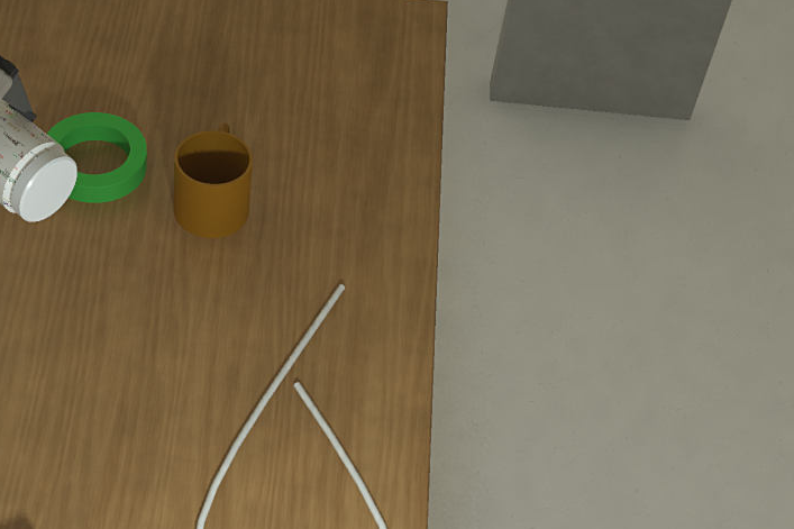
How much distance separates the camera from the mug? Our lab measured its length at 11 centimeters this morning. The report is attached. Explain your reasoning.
True size ≈ 11.0 cm, as given
Endpoints: (213, 130), (213, 237)
Size in pixels = 237 - 130 = 107 px
Focal length ≈ 1690 px
Depth = focal length · true size / size in pixels = 1690 · 11.0 / 107 = 173.7 cm
